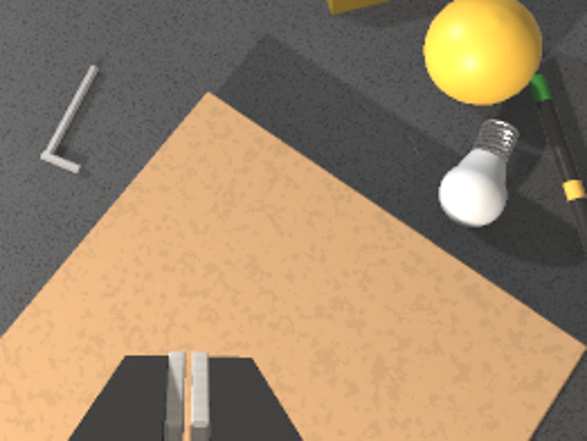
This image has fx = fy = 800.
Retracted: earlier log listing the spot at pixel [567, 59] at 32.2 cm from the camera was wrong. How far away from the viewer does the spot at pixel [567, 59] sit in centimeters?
40.6 cm
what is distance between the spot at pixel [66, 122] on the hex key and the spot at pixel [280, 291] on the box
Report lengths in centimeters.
14 cm
